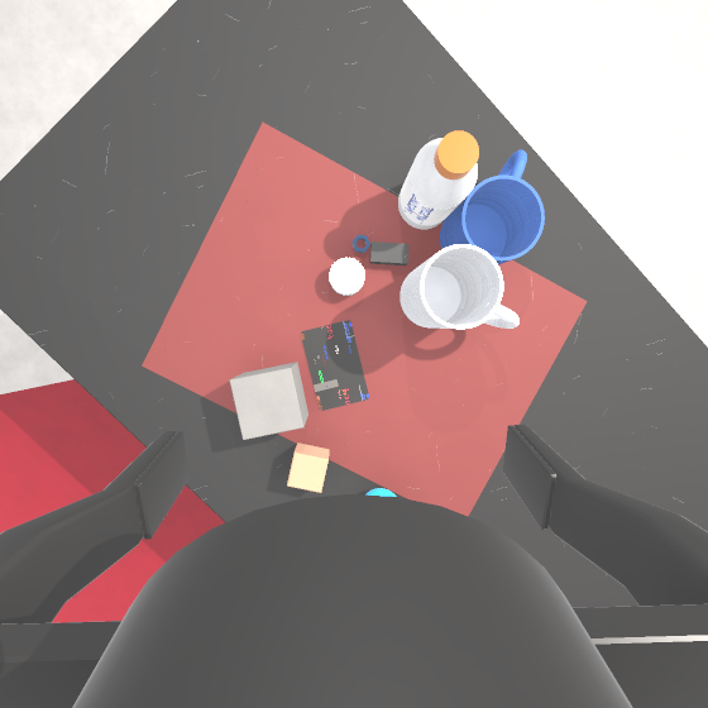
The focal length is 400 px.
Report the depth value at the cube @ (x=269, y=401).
36.4 centimetres

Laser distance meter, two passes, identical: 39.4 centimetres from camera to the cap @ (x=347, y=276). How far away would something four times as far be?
157.6 centimetres

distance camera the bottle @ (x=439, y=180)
31 centimetres

